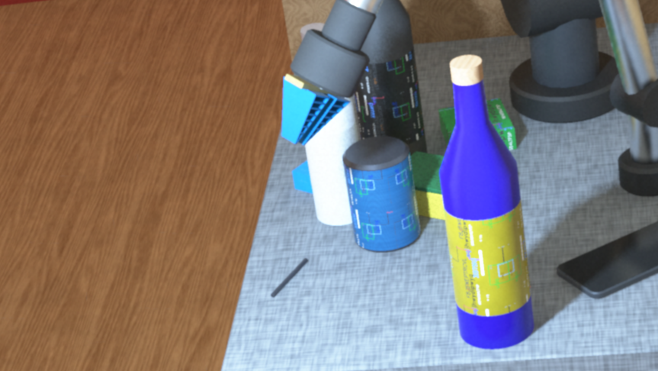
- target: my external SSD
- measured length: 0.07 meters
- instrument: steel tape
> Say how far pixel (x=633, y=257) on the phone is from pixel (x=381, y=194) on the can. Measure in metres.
0.28 meters
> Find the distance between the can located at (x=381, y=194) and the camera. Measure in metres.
2.13 meters
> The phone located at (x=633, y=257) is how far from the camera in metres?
2.07 meters
